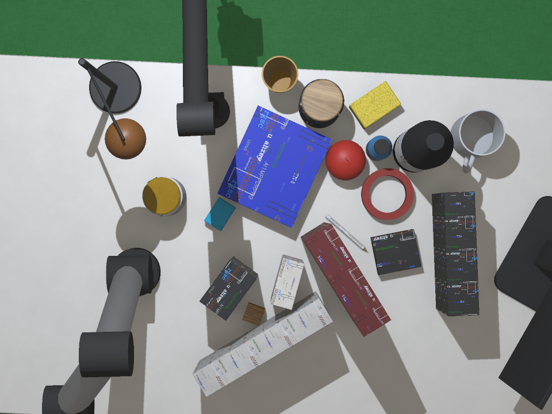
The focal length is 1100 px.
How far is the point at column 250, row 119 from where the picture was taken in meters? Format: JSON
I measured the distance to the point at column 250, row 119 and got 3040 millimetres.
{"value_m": 3.04}
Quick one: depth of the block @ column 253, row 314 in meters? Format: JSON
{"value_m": 3}
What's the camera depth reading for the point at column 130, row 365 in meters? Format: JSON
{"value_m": 2.47}
